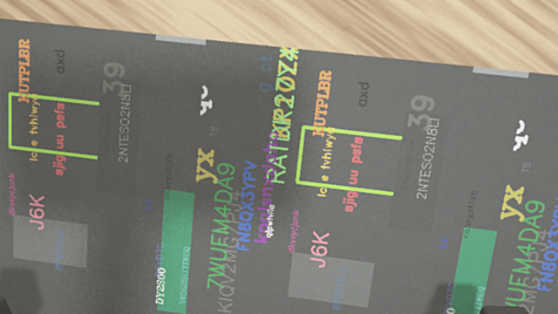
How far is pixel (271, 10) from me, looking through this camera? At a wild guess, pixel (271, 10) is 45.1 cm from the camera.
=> ~12.2 cm
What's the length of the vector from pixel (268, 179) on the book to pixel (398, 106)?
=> ~3.8 cm
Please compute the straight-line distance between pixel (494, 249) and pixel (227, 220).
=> ~7.1 cm
